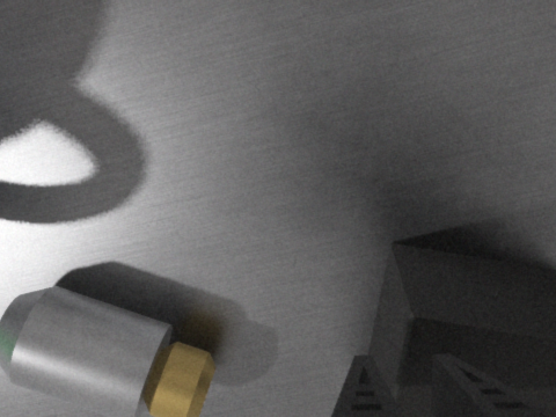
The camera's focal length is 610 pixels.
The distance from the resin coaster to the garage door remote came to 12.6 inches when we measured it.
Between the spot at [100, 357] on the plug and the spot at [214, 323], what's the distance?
1.3 inches
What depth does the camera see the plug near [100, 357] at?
5.5 inches
